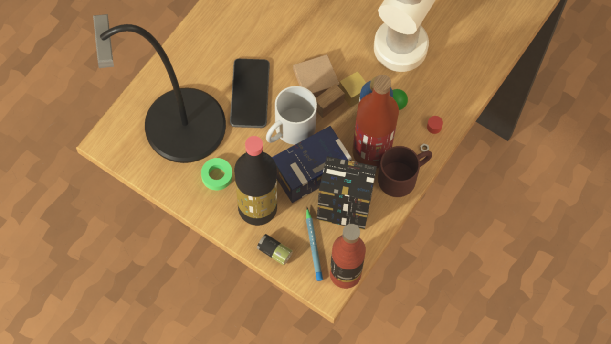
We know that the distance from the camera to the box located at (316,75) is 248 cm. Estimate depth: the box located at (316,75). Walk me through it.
Distance from the camera ~ 248.0 cm (given)
Answer: 248.0 cm
